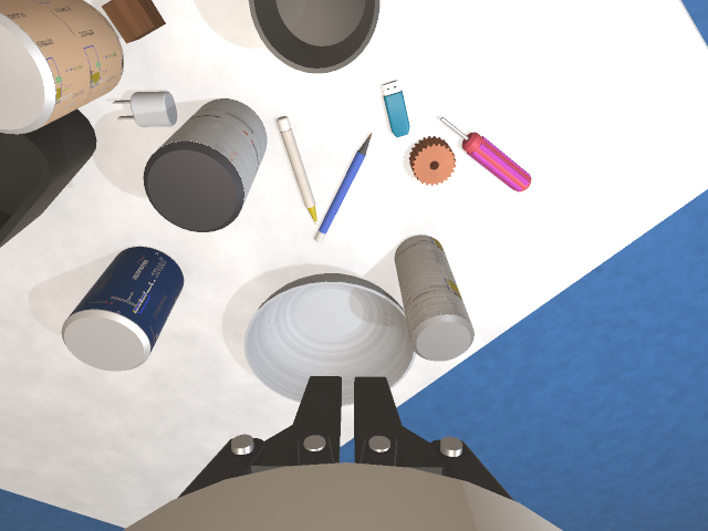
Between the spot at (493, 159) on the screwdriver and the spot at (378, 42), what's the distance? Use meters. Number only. 0.142
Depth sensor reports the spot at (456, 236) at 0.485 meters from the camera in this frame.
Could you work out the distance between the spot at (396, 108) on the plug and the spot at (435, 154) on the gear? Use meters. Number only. 0.055
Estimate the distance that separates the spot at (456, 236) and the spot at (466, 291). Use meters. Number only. 0.082
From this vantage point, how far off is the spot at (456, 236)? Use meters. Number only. 0.485
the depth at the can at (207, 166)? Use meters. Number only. 0.296
